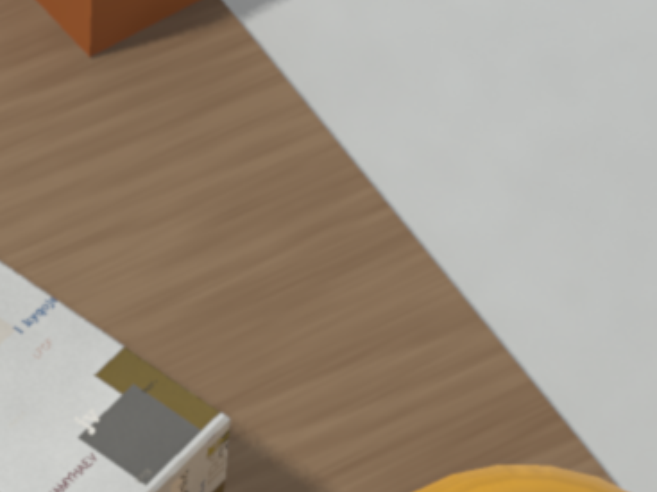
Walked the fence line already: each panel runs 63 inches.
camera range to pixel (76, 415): 26.2 inches.
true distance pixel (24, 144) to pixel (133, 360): 4.5 inches.
